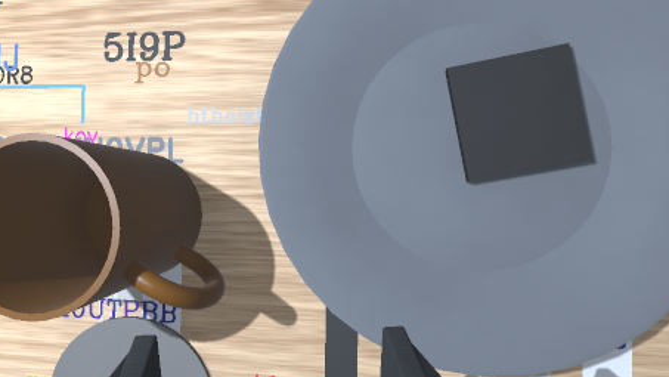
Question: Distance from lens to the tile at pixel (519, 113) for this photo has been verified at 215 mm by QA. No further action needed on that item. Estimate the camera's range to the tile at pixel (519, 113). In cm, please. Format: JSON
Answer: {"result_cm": 21.5}

